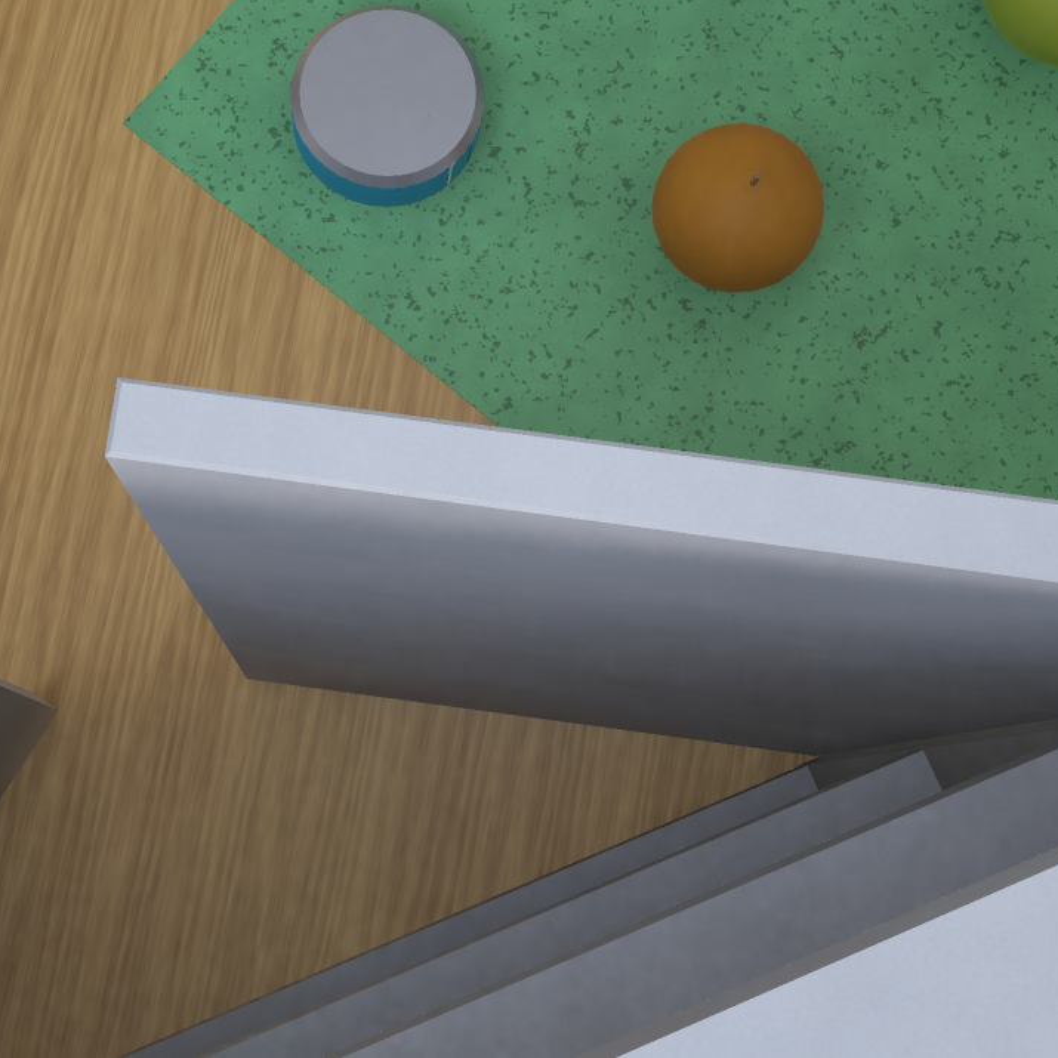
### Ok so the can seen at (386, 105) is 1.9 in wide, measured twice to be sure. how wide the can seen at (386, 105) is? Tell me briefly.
The can seen at (386, 105) has a width of 1.9 in.

